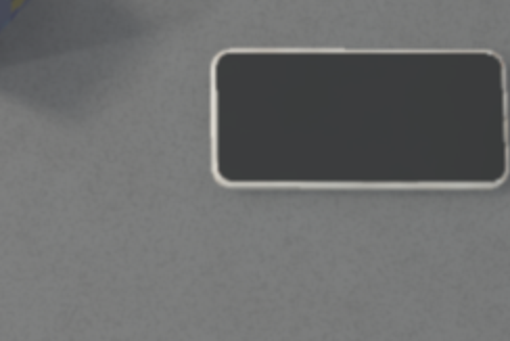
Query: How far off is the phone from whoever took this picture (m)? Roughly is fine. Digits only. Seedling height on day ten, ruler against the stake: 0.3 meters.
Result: 1.3
